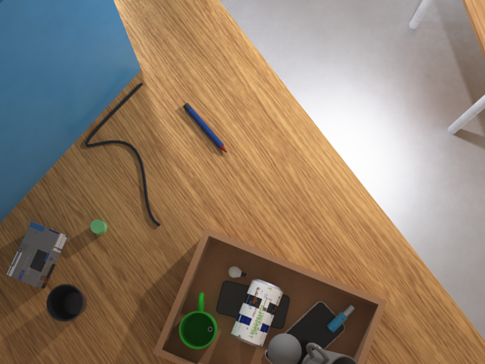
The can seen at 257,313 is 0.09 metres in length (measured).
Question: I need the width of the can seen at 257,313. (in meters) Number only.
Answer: 0.05

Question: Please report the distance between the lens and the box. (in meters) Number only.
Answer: 0.99

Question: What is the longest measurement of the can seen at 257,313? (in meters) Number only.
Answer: 0.09

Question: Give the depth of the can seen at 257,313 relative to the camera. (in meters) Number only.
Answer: 0.98

